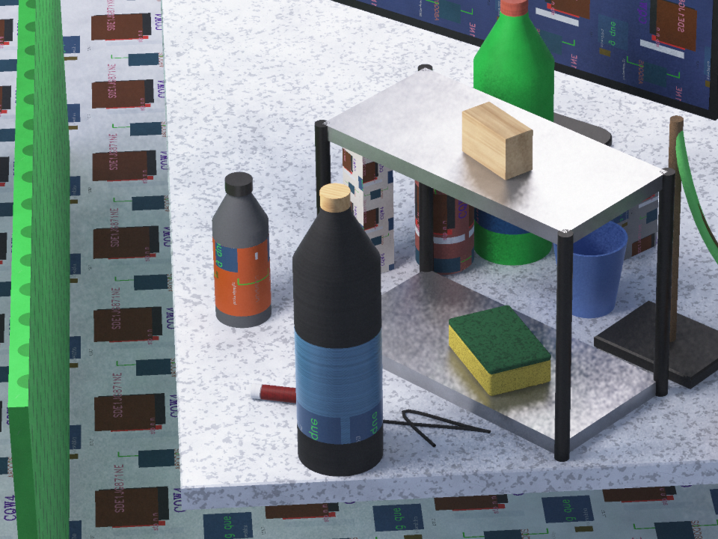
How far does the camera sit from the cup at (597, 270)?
4.1 meters
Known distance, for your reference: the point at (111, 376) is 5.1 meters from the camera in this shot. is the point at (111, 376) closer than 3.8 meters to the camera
no
